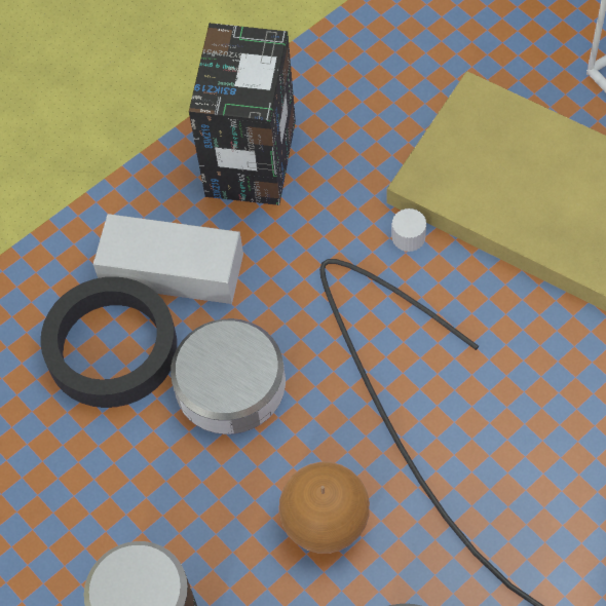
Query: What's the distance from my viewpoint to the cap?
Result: 120.2 cm
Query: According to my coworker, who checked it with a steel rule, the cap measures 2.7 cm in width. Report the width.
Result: 2.7 cm
